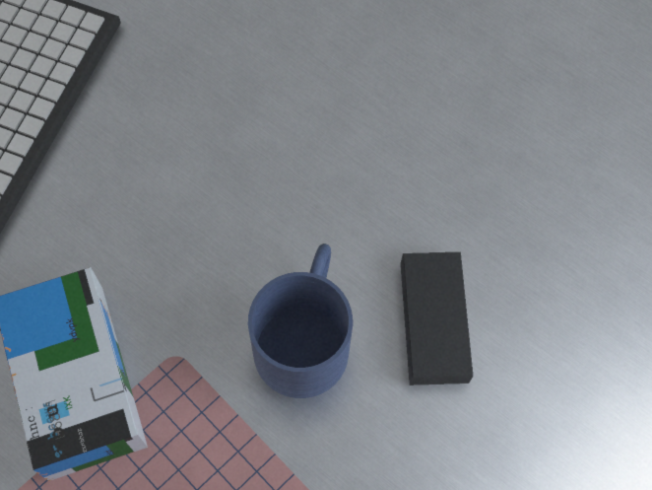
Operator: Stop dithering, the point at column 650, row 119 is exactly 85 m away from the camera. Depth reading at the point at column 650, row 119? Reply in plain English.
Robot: It looks closer to 84.6 cm, so I'd double-check that 85 m.
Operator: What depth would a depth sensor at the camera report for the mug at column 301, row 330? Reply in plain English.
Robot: I'd say 76.1 cm.
